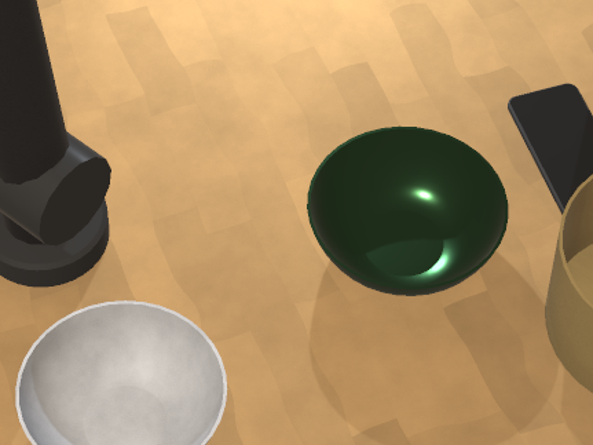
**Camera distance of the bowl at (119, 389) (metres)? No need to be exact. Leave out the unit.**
1.6

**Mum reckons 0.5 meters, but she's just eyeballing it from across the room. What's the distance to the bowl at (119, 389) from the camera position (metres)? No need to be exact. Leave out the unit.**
1.6

